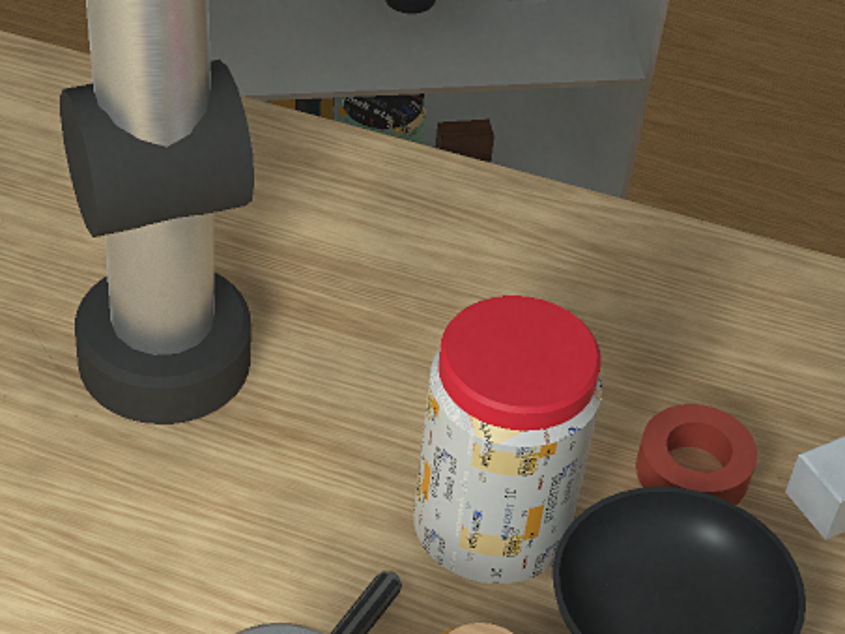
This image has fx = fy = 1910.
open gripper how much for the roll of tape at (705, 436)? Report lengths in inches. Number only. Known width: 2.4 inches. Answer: 2.4
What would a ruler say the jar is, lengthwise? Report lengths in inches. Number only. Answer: 5.9
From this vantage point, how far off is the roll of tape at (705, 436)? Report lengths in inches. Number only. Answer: 41.2
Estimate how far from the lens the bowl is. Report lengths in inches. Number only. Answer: 38.8
